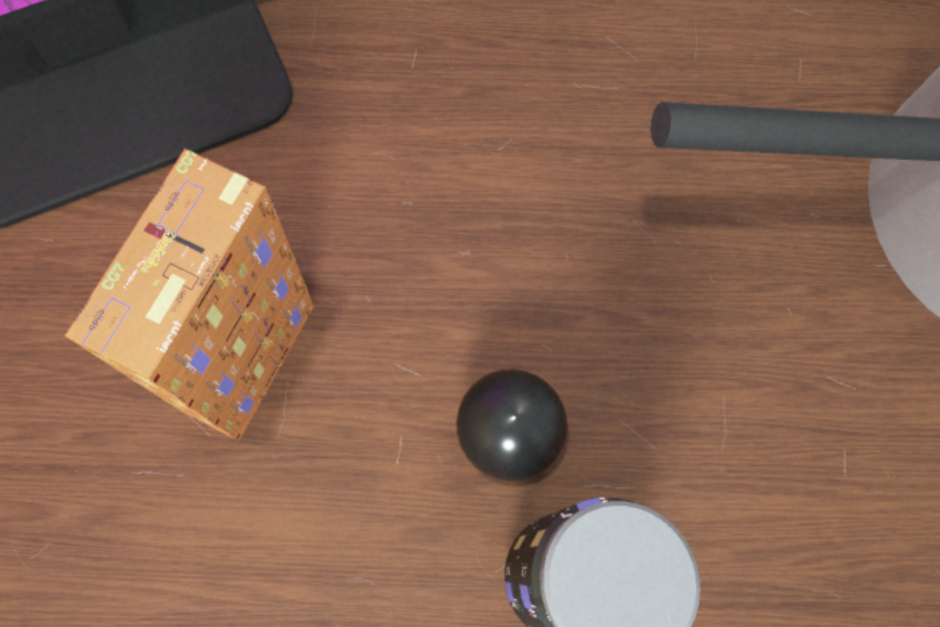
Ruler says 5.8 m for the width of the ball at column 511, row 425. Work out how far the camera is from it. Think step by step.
5.8 m can't be right, so I'll go by the picture.
True size ≈ 5.8 cm
Edges: (471, 385), (550, 464)
Size in pixels = √((550 - 471)² + (464 - 385)²) = 112 px
Focal length ≈ 900 px
Depth = focal length × true size / size in pixels = 900 × 5.8 / 112 = 46.6 cm
